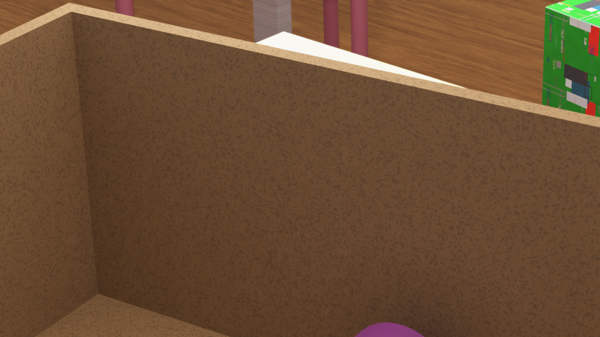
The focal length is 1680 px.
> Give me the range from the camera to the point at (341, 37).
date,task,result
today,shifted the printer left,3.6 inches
Its depth is about 138.5 inches.
